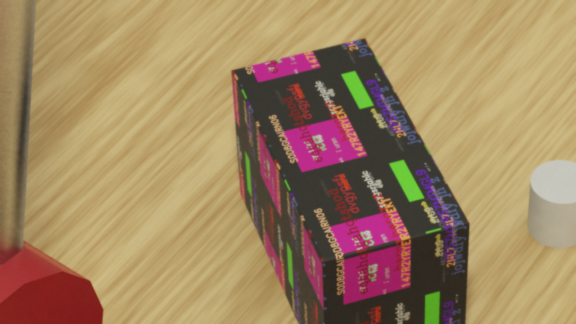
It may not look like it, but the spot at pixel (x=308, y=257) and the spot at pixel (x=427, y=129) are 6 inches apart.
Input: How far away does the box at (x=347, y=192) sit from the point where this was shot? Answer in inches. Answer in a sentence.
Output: The depth is 28 inches.
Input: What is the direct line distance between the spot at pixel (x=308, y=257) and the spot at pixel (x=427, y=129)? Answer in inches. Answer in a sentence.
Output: I get 6 inches.
